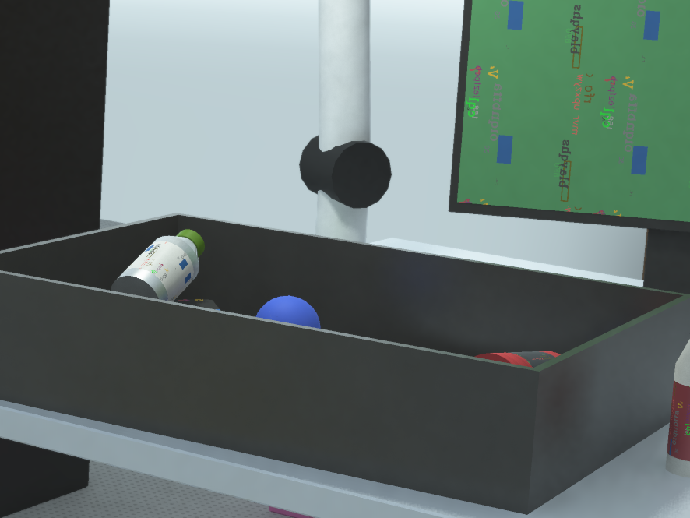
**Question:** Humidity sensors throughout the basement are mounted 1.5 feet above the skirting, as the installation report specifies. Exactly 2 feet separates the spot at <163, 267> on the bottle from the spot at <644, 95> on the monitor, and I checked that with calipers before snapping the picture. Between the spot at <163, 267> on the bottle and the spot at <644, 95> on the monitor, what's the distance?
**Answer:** As the crow flies, the spot at <163, 267> on the bottle to the spot at <644, 95> on the monitor is 2 feet.

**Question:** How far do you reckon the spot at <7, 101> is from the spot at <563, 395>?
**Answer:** Measured in 3D, the distance from the spot at <7, 101> to the spot at <563, 395> is 8.3 feet.

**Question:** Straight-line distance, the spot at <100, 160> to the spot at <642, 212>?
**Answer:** The segment joining the spot at <100, 160> and the spot at <642, 212> has a length of 7.4 feet.

